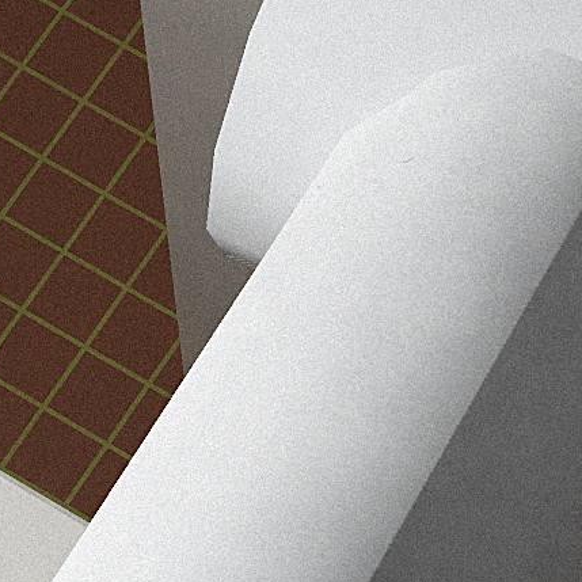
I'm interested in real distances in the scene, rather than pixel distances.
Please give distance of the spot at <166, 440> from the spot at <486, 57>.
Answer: Measured in 3D, the distance from the spot at <166, 440> to the spot at <486, 57> is 8.7 cm.
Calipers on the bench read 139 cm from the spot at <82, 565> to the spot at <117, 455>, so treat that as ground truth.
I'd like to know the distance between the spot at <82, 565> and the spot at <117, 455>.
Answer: The Euclidean distance from the spot at <82, 565> to the spot at <117, 455> measures 139 cm.
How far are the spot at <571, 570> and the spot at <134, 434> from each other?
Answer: The spot at <571, 570> and the spot at <134, 434> are 138.8 cm apart.
